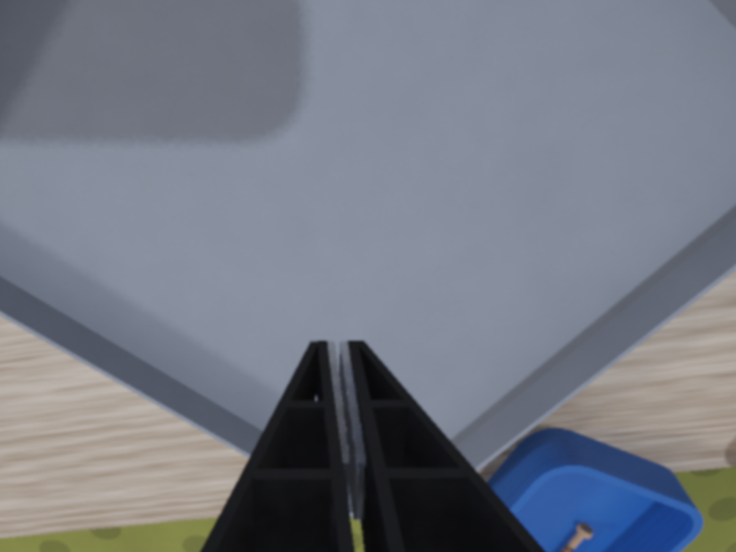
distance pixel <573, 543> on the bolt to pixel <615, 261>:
16.1 cm
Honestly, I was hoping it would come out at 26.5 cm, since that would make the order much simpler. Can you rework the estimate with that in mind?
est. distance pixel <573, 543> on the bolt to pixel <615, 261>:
16.1 cm
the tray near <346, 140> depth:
23.6 cm
